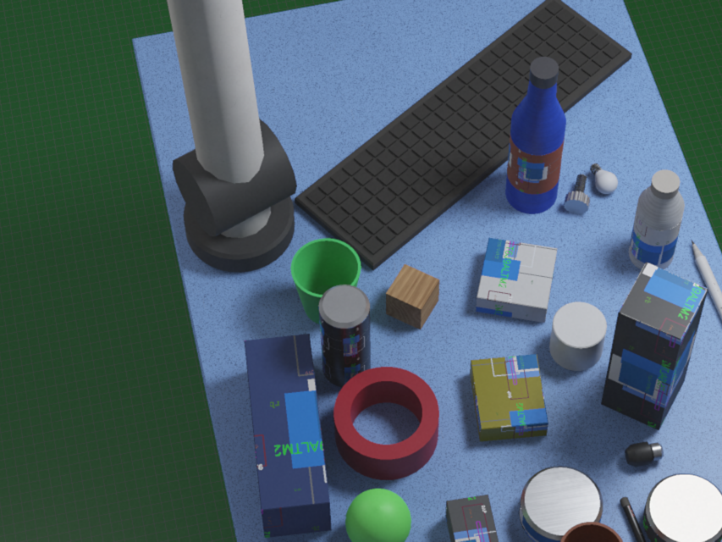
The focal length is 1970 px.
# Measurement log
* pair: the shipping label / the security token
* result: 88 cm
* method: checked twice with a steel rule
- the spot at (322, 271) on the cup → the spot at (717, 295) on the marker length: 44 cm
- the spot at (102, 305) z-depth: 311 cm
